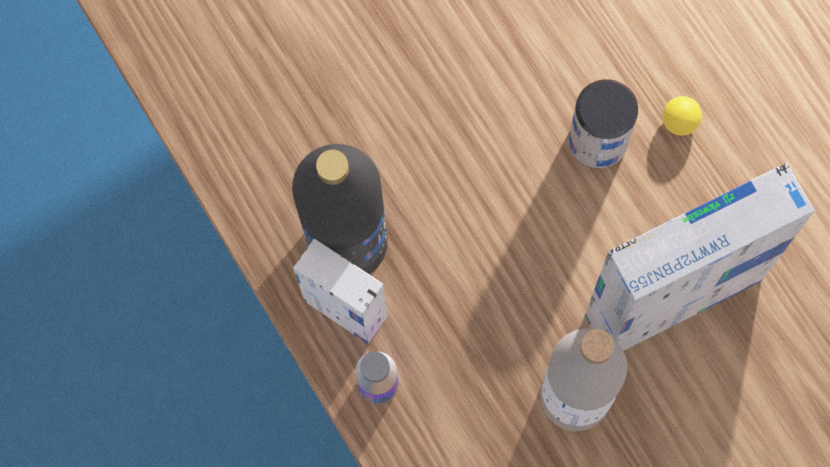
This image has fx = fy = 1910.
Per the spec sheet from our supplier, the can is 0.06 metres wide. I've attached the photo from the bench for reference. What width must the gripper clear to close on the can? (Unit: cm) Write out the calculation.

Physical size = 6.0 cm (given)
No estimate is needed, so the answer is 6.0 cm.
